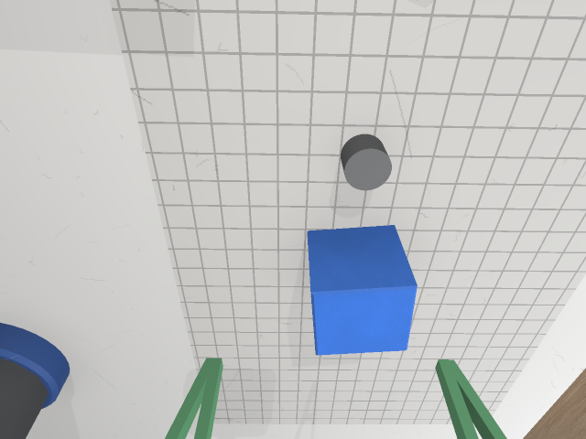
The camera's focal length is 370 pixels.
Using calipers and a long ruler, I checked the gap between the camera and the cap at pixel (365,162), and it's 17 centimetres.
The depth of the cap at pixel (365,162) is 17 centimetres.
